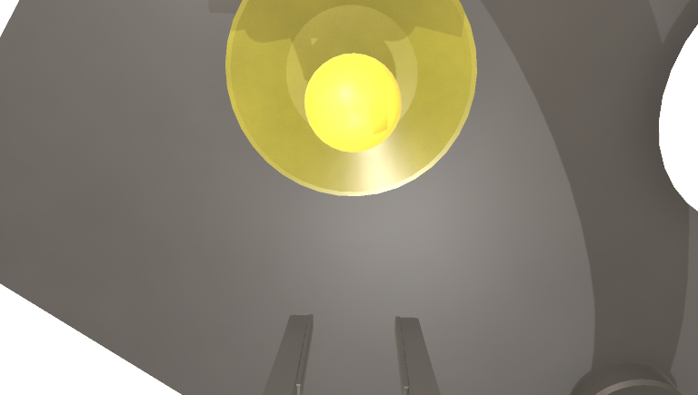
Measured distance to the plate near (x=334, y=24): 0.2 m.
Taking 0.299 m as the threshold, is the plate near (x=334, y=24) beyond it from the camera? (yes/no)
No.
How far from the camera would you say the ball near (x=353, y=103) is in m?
0.17
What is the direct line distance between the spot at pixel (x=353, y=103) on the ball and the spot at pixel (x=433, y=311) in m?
0.147
